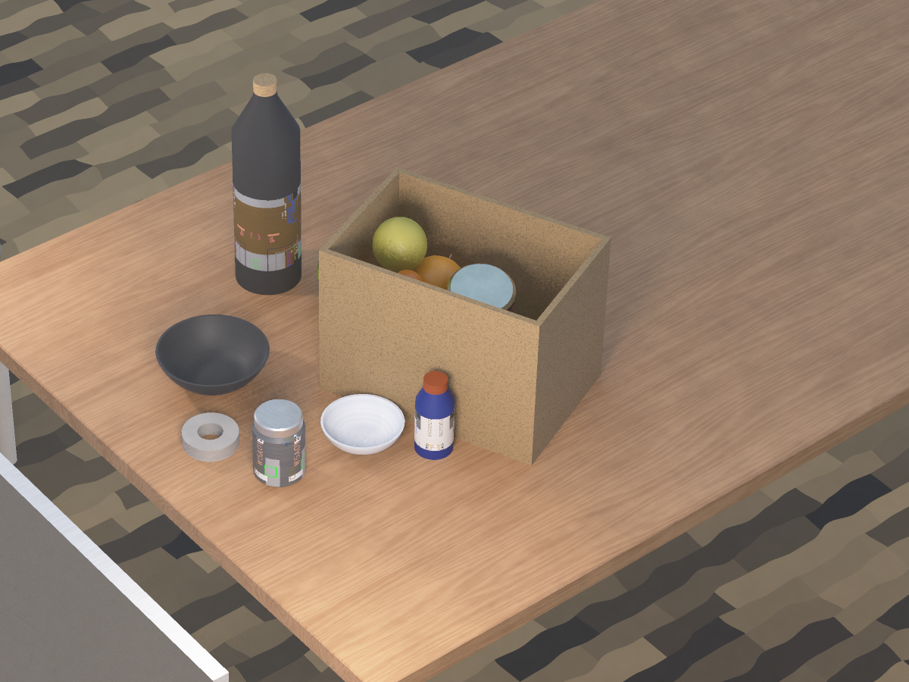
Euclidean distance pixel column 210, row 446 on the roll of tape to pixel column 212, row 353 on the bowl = 20 cm
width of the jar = 6 cm
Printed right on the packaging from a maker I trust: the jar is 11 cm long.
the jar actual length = 11 cm
